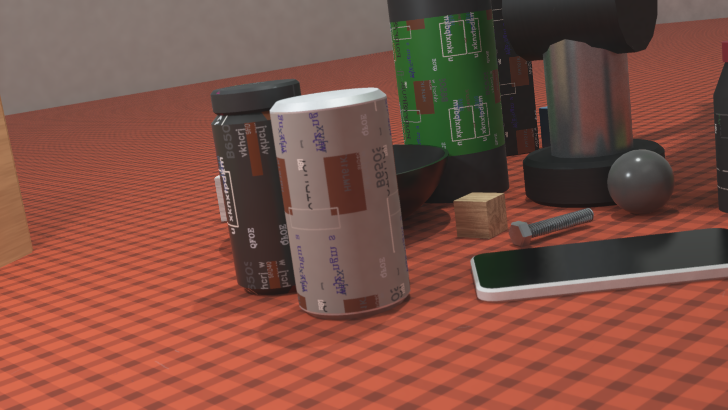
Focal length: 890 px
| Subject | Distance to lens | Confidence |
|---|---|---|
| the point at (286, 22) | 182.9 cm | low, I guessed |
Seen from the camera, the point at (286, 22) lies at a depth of 377.1 cm.
